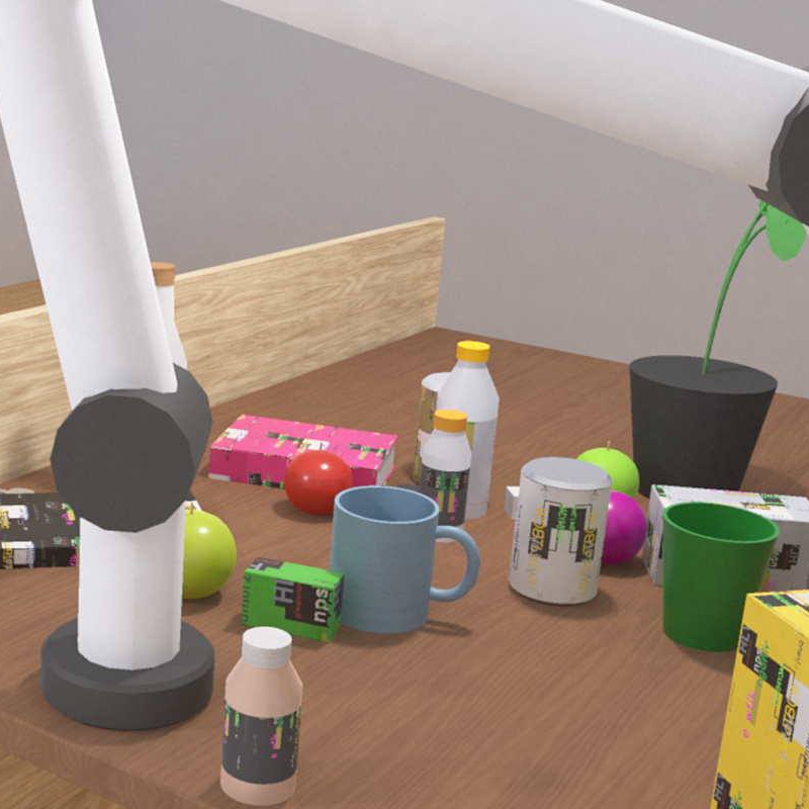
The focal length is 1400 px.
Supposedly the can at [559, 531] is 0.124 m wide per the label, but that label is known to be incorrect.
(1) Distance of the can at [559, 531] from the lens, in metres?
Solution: 1.154
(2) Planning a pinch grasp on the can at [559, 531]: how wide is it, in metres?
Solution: 0.073
